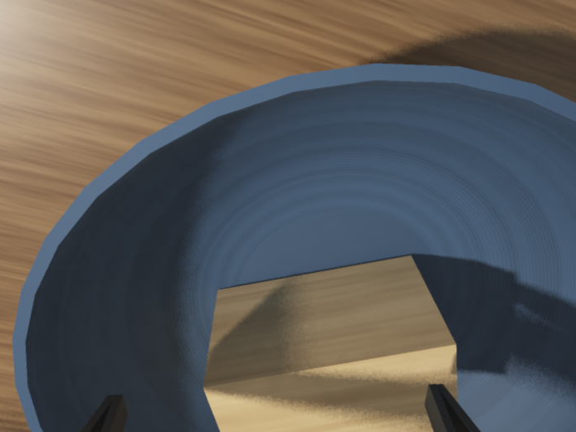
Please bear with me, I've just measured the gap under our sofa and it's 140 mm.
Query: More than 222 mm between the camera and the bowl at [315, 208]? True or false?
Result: False.
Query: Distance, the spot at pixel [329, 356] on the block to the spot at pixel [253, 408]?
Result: approx 26 mm
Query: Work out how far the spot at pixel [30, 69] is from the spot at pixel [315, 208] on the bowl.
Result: approx 92 mm
